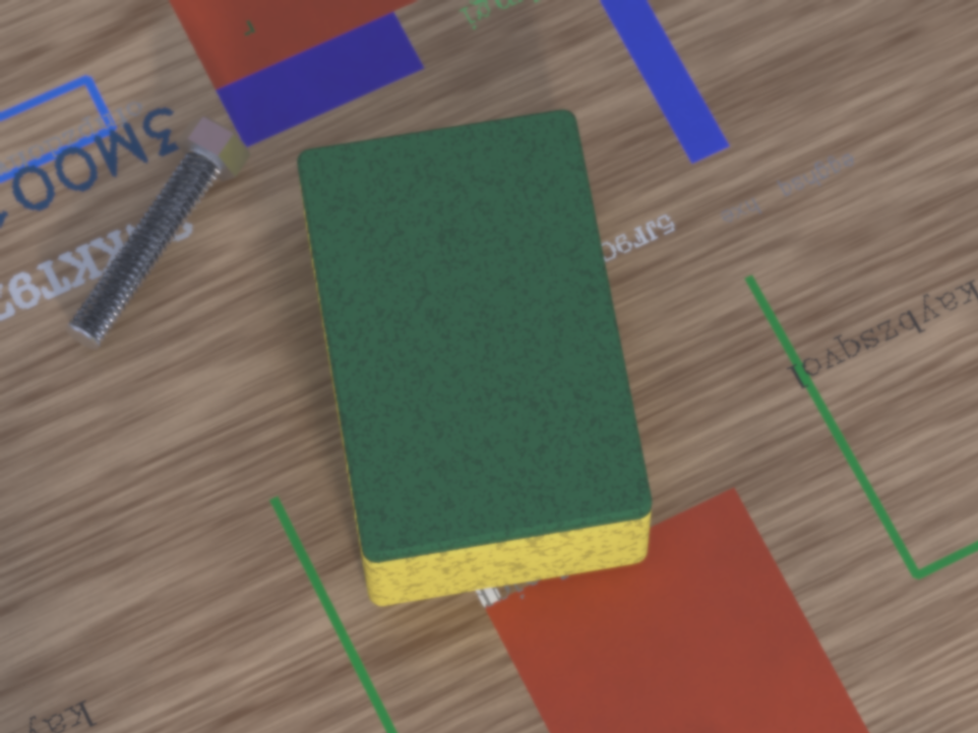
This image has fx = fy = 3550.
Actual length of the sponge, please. I'd say 112 mm.
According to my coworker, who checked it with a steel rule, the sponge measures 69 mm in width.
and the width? According to the information above, 69 mm.
